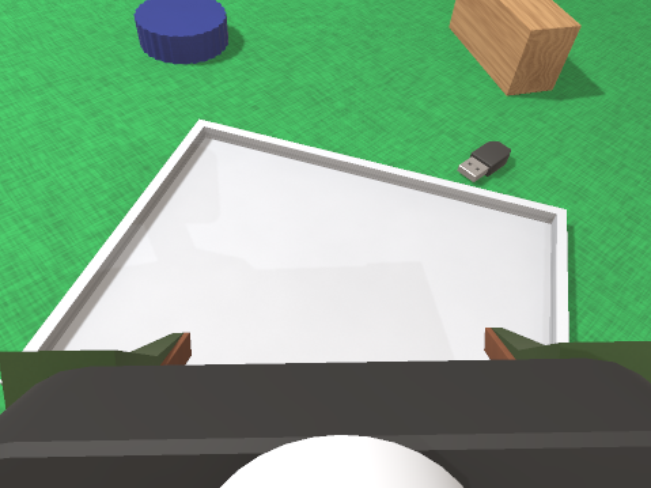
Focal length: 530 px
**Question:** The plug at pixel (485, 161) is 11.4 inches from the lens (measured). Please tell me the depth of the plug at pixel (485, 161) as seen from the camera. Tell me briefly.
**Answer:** The stated value is 11.4 inches.

